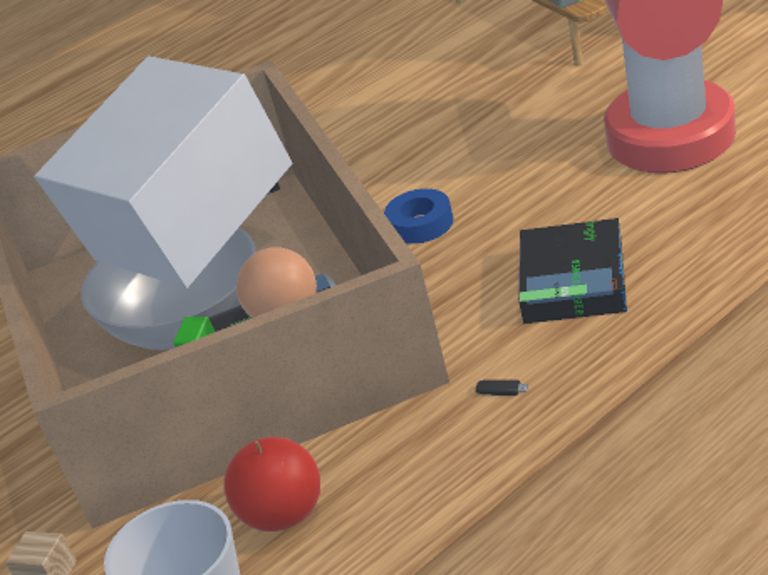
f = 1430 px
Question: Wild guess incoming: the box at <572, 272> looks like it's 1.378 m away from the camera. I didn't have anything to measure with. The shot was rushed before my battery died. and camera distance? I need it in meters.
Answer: 1.202 m

